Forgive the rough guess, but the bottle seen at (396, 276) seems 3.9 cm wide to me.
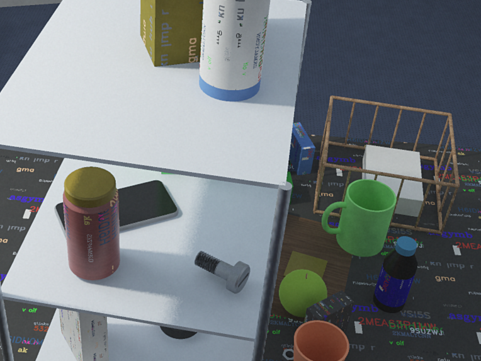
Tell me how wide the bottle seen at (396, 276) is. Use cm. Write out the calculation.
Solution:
Distance ~ 115.6 cm
Edges: (381, 269), (412, 279)
Apparent size = sqrt((412 - 381)**2 + (279 - 269)**2) = 33 px
Focal length ~ 750 px
Physical size = distance * apparent size / focal length = 115.6 * 33 / 750 = 5.1 cm
